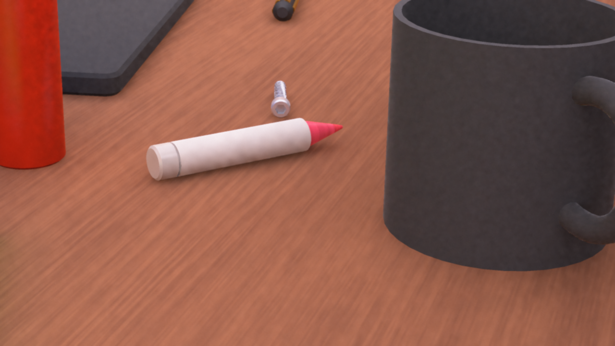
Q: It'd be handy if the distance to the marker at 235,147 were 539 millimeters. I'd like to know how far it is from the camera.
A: Measured from the camera, the marker at 235,147 is 510 millimeters away.
